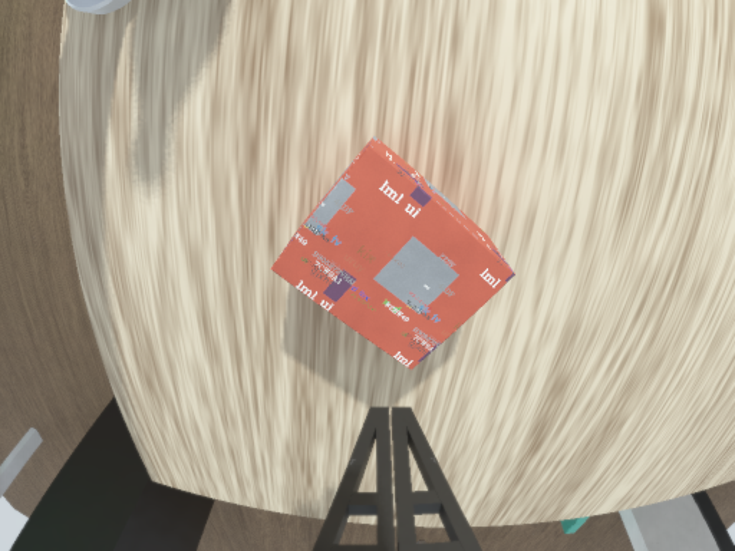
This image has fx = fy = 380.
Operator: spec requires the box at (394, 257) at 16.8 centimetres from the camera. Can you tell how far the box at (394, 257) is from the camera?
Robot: 19.6 centimetres
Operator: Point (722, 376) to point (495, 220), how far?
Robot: 37.9 centimetres
